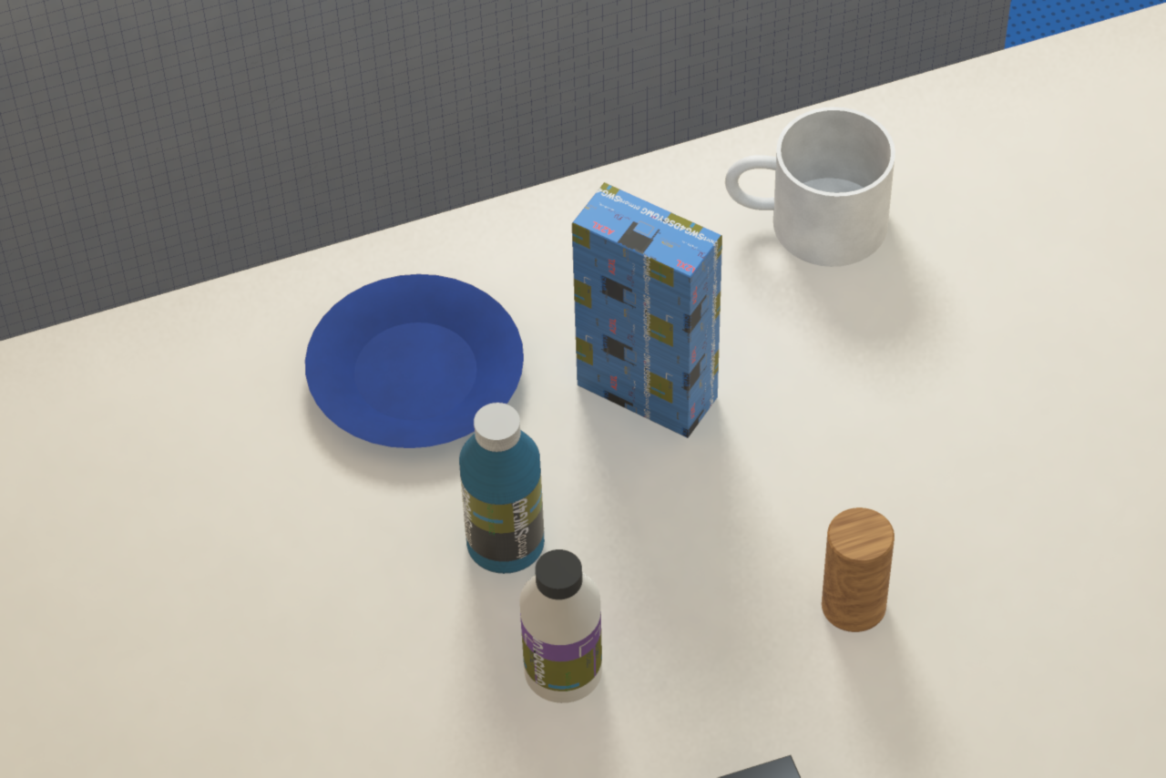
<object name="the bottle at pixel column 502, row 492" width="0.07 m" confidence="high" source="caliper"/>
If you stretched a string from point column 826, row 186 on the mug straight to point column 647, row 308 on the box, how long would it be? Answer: 0.37 m
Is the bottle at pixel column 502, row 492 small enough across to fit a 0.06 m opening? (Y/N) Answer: N
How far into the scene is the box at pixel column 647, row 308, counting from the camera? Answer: 2.66 m
